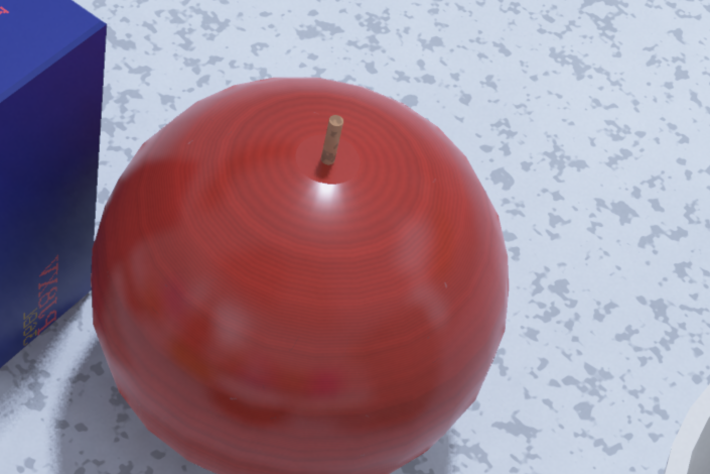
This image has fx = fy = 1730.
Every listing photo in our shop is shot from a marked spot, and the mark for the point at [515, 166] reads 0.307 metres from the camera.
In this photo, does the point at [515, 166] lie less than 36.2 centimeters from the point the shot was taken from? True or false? true
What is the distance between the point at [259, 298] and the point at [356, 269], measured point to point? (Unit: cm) 1.3 centimeters
